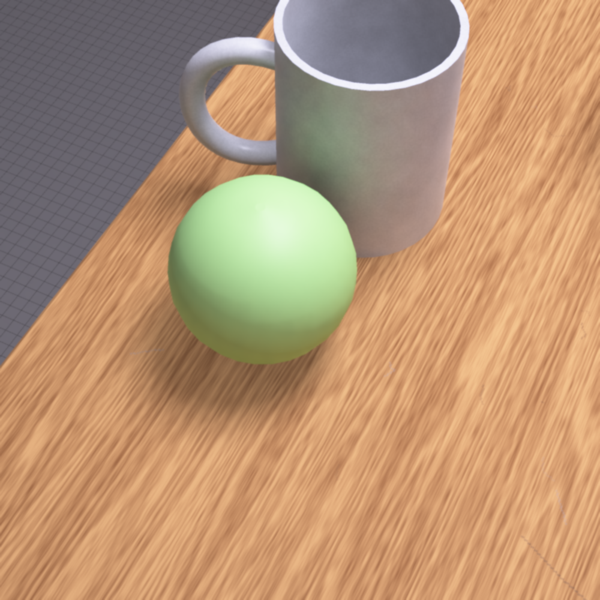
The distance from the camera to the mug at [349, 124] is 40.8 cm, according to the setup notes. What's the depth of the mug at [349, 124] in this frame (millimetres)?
408 mm
